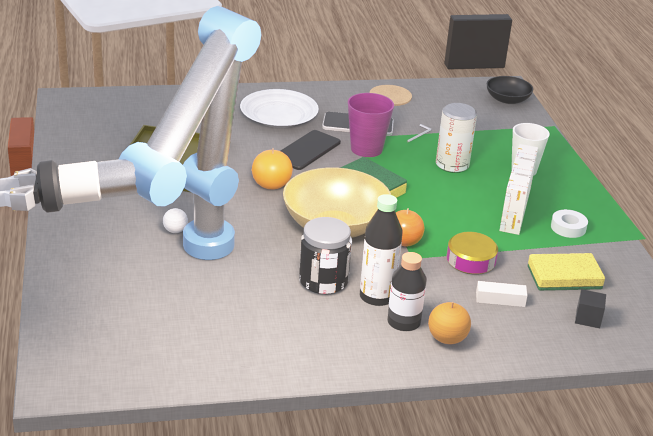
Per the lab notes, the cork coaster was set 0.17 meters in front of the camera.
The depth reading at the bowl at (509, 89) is 2.5 meters.
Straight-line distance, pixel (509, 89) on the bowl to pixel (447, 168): 0.4 meters.
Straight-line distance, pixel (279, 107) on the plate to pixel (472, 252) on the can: 0.6 meters.
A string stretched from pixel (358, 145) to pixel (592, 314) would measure 0.6 meters.
